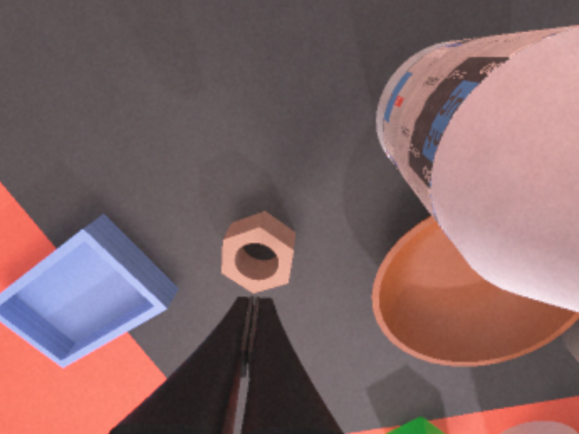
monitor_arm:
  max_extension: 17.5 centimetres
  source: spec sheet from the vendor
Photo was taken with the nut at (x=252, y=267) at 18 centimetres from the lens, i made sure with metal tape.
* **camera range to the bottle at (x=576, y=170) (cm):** 4.8
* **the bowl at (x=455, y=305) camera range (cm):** 18.7
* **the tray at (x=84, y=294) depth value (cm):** 20.5
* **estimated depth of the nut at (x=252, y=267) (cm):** 18
